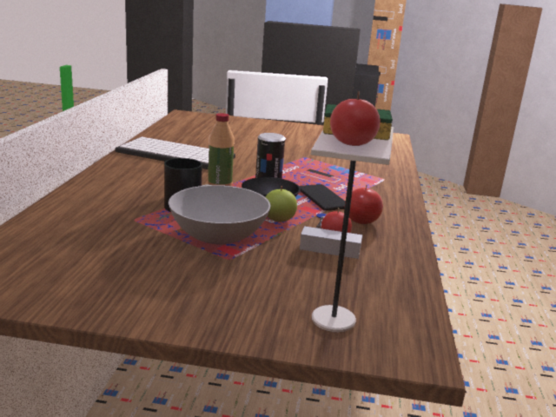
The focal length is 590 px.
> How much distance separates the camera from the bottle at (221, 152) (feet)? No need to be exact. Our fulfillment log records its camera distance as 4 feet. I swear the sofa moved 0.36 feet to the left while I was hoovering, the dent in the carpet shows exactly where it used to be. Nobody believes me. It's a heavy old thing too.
4 feet
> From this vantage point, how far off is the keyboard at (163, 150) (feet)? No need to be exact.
5 feet
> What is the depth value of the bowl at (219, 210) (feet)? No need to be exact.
4 feet
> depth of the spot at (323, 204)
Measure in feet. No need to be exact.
4 feet
